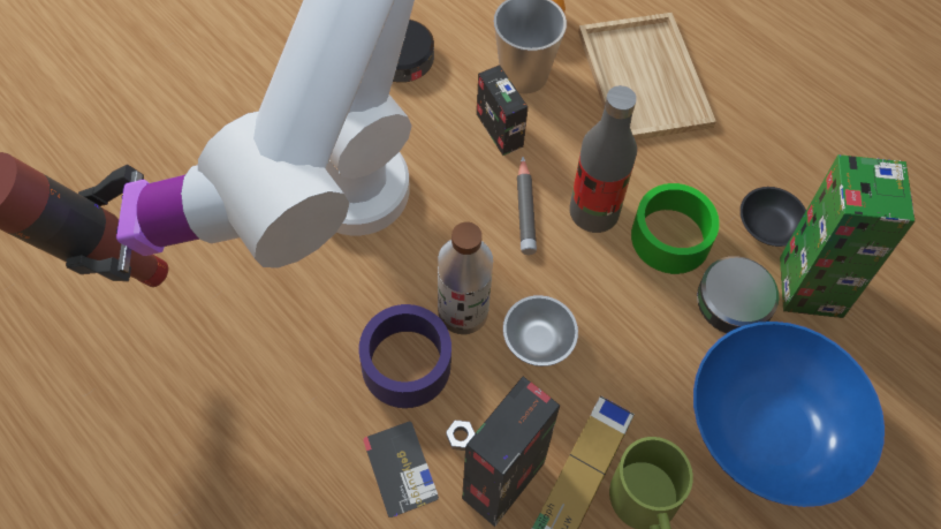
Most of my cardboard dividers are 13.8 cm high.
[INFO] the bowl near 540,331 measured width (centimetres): 7.9
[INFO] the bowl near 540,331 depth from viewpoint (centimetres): 118.9
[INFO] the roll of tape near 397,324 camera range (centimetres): 117.2
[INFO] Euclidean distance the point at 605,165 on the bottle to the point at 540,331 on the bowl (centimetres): 20
